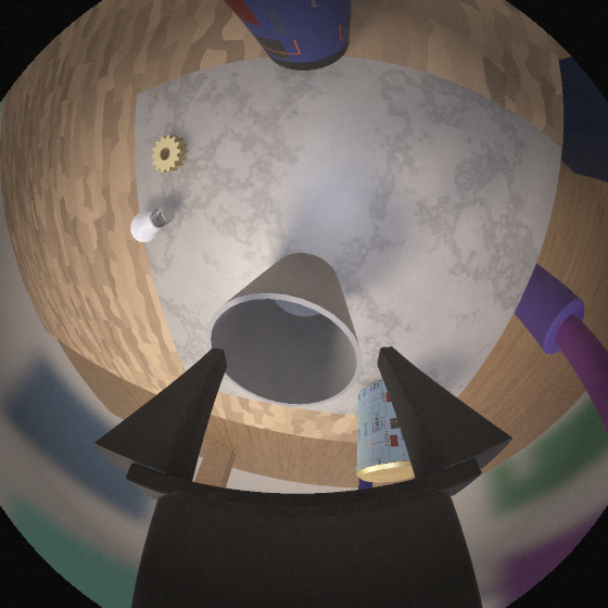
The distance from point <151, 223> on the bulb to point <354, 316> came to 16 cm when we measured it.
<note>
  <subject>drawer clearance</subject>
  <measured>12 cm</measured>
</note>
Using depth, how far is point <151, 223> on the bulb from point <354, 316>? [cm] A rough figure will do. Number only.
16
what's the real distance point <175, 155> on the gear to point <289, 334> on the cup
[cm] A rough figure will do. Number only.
14
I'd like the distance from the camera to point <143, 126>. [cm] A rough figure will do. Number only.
10
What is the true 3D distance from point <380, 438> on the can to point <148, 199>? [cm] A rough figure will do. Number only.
26
